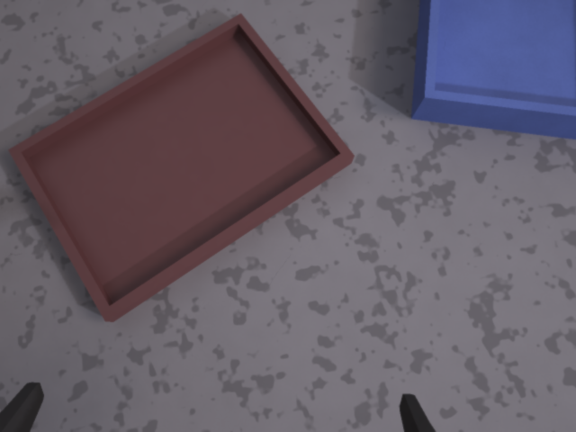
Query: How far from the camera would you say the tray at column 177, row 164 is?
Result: Approximately 223mm
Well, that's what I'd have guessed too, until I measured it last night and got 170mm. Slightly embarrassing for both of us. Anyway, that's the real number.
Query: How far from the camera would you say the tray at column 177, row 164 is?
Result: 170mm
